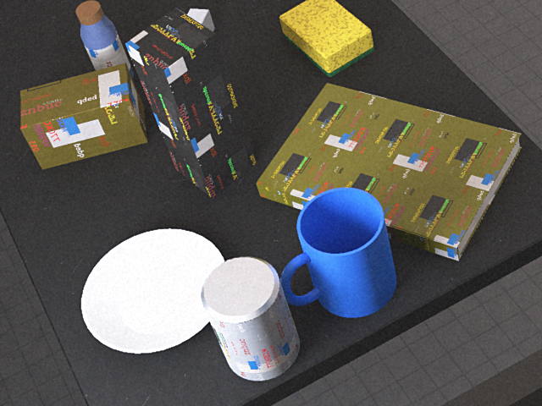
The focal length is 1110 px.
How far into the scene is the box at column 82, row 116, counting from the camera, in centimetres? About 126.8 cm
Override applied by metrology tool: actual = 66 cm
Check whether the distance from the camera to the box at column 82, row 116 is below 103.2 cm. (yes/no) Yes
